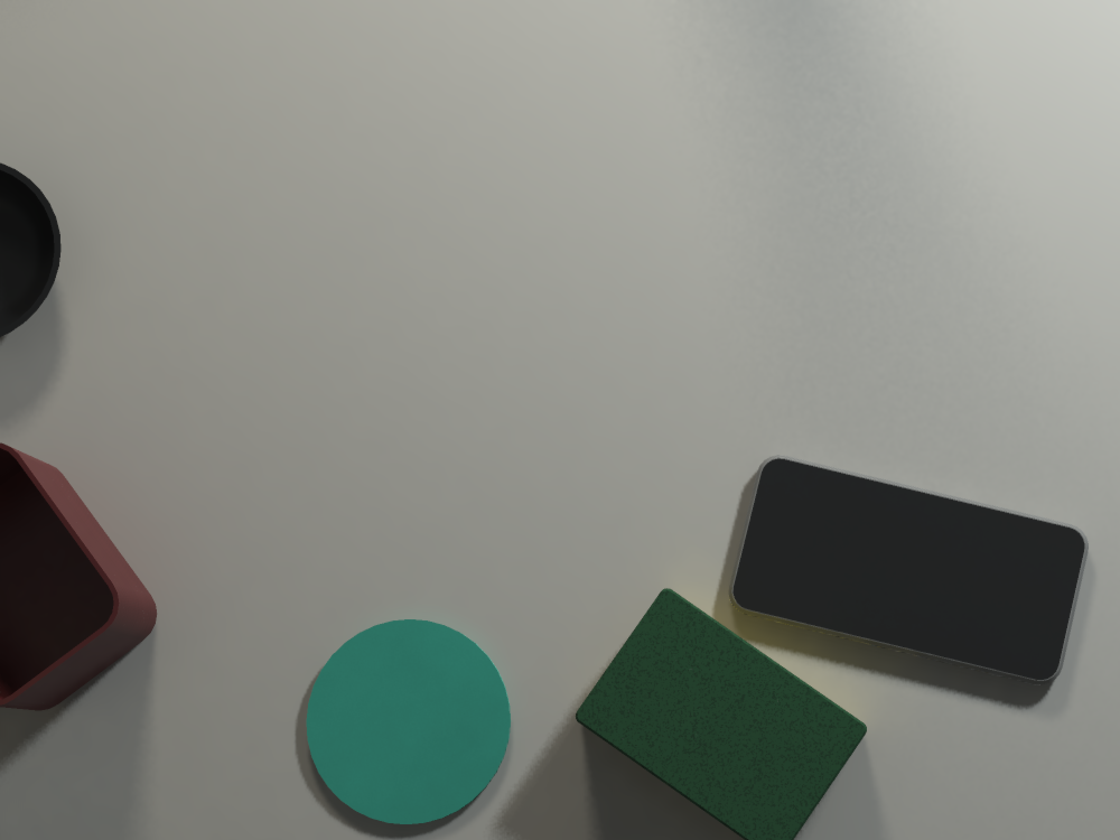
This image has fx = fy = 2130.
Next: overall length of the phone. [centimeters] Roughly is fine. ~15 cm
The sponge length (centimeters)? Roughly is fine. ~11 cm
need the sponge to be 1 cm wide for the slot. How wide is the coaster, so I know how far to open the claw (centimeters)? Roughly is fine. ~9 cm
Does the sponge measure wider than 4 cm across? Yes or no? yes
